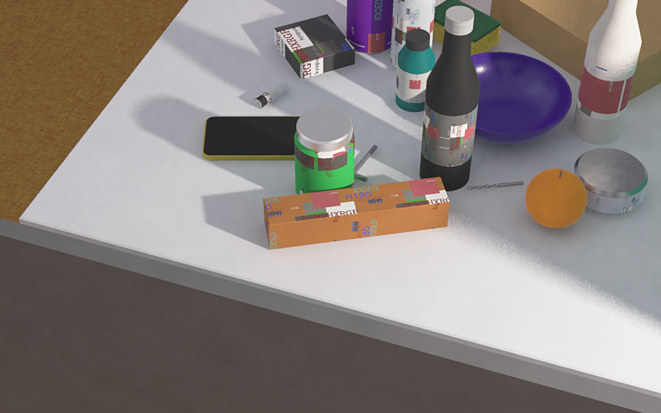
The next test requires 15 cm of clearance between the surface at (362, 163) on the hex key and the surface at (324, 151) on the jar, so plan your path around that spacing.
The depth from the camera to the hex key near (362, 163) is 142 cm.
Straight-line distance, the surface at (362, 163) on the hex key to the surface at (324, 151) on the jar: 12 cm.
